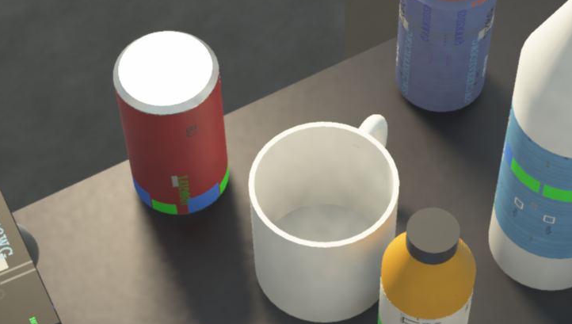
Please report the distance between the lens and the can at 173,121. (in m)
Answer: 0.885
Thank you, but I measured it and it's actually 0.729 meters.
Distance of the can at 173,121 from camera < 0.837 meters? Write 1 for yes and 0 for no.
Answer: 1
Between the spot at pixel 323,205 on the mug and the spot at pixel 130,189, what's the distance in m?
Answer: 0.11
